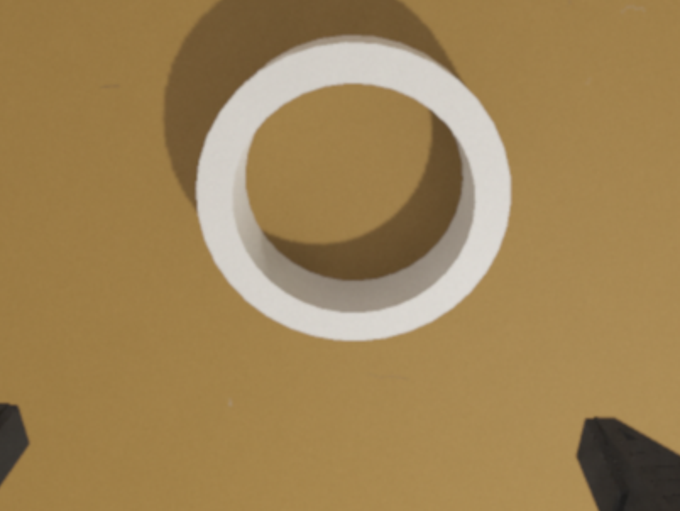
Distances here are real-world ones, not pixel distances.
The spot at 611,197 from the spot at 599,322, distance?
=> around 0.052 meters
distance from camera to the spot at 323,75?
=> around 0.172 meters
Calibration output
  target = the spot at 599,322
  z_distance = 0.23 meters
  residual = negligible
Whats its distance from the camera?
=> 0.23 meters
